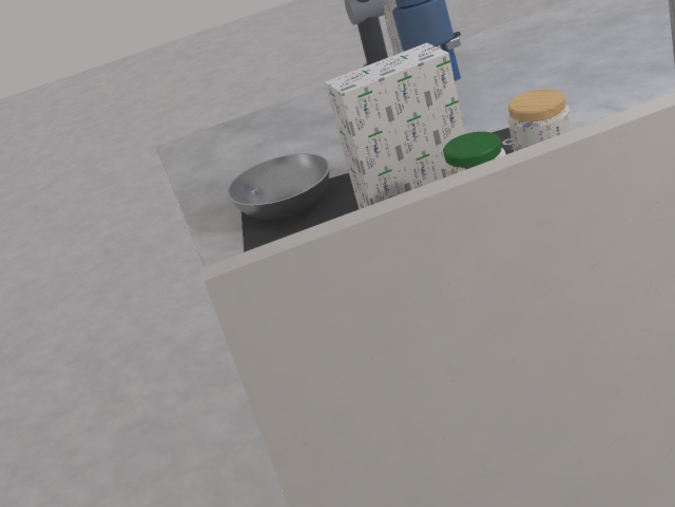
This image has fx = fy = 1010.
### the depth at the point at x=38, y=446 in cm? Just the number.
262.4

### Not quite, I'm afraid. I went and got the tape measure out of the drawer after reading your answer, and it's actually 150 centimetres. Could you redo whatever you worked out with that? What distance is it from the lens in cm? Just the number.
150

